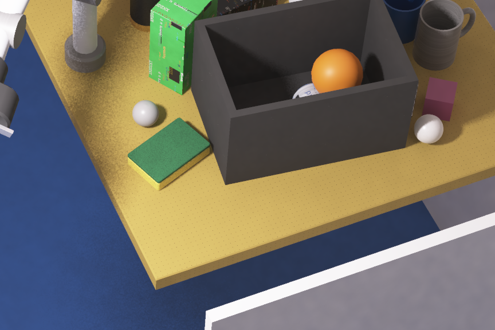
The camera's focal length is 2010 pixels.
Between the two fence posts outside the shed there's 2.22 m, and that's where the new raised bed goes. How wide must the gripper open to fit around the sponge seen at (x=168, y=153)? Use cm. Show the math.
Distance ~ 317.2 cm
Edges: (154, 134), (183, 172)
Size in the image = sqrt((183 - 154)**2 + (172 - 134)**2) = 48 px
Real size = distance * size in the image / focal length = 317.2 * 48 / 2010 = 7.6 cm
